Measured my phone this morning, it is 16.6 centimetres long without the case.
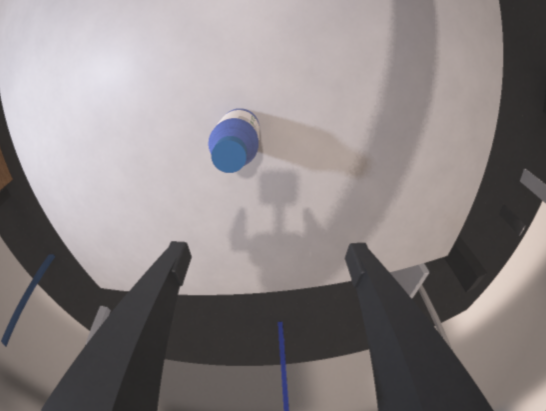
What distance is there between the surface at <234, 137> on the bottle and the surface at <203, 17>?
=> 16.9 centimetres.
